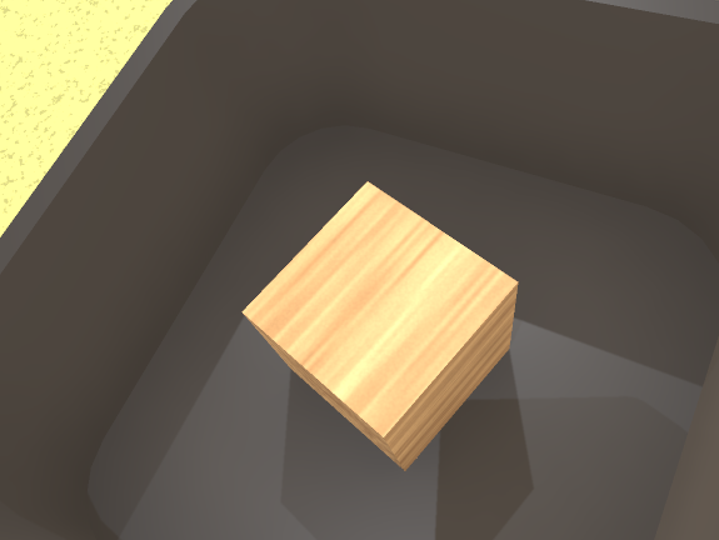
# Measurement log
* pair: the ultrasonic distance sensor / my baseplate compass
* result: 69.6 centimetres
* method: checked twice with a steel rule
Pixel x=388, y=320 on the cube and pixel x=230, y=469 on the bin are 7.4 centimetres apart.
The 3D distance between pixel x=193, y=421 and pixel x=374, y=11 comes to 13 centimetres.
